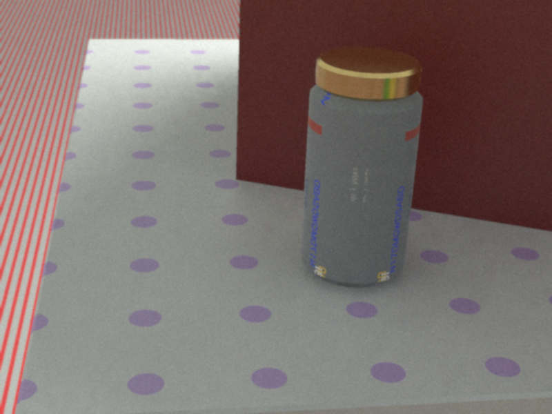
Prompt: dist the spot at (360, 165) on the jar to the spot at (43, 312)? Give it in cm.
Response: The vector from the spot at (360, 165) on the jar to the spot at (43, 312) has a length of 18.5 cm.

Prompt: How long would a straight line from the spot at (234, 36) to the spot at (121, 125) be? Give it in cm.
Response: Going straight from the spot at (234, 36) to the spot at (121, 125) covers 282.7 cm.

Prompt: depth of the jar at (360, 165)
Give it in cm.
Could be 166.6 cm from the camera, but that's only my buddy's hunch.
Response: The z-distance from the camera to the jar at (360, 165) is 48.1 cm.

